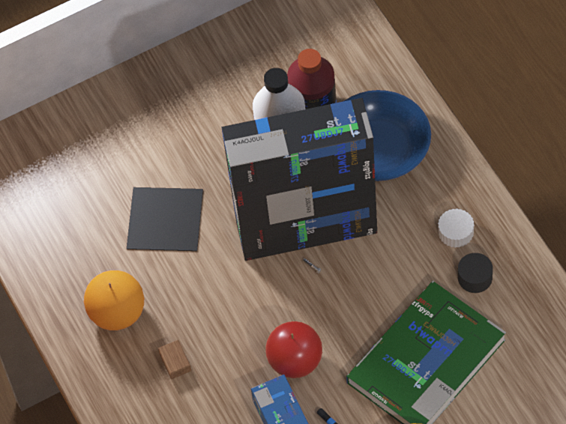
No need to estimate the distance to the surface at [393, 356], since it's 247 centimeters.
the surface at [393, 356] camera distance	247 centimeters
